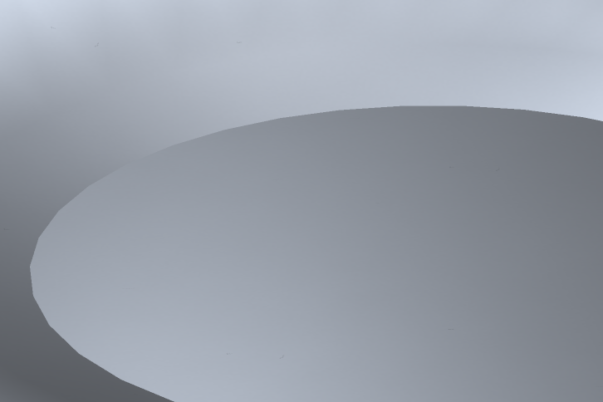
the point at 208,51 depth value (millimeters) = 552
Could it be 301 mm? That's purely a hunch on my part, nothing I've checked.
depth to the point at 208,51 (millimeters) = 552
